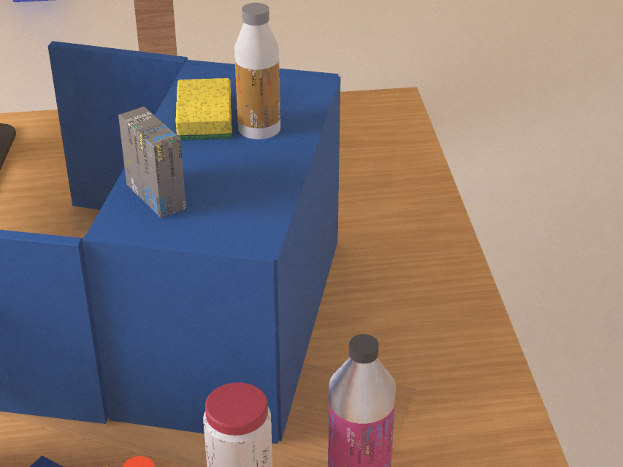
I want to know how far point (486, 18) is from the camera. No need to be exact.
3.94 m

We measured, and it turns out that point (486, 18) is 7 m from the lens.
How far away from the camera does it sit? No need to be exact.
7 m

